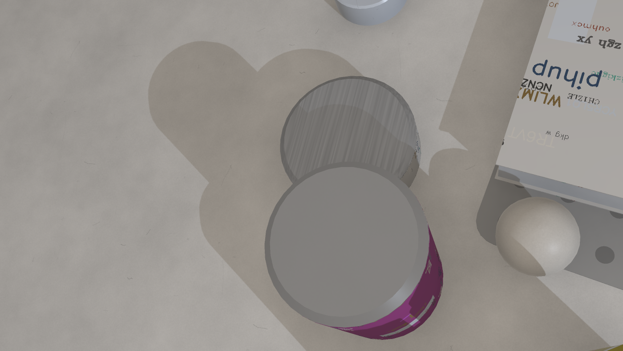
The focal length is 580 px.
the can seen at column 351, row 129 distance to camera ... 34.9 centimeters
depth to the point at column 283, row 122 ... 40.3 centimeters
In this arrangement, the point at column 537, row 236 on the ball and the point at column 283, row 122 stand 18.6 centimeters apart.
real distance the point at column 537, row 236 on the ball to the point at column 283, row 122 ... 18.6 centimeters
